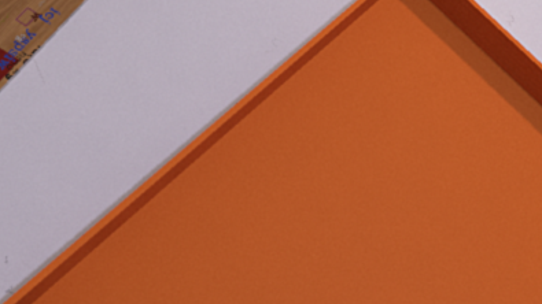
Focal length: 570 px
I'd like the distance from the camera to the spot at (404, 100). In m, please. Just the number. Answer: 0.268
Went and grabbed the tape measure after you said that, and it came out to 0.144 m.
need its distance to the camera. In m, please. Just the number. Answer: 0.144
